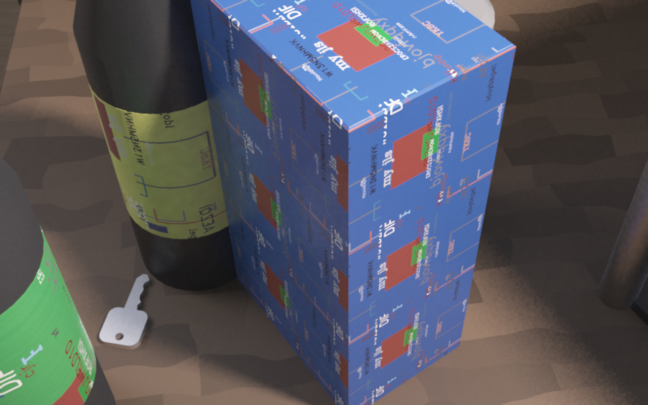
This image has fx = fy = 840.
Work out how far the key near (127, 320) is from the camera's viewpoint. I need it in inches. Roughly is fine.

The range from the camera to the key near (127, 320) is 15 inches.

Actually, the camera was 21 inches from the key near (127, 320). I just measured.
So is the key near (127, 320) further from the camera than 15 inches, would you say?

yes

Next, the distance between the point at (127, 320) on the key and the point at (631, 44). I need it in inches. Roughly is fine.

Measured point to point, the point at (127, 320) on the key and the point at (631, 44) are 19 inches apart.

